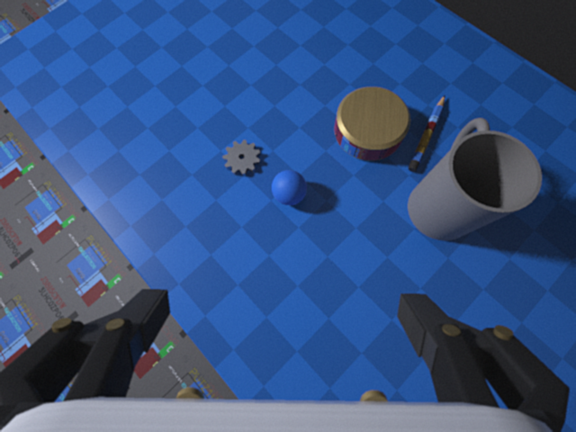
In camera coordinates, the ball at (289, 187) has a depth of 33.3 cm.
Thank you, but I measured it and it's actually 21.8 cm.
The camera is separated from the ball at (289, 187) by 21.8 cm.
